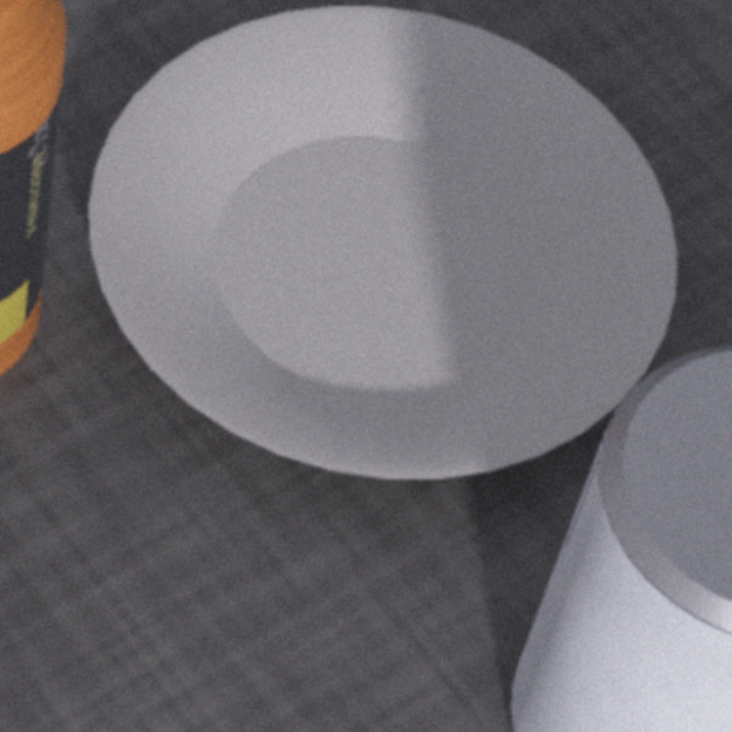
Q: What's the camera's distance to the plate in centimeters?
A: roughly 80.5 cm
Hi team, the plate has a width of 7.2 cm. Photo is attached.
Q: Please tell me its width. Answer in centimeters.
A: 7.2 cm
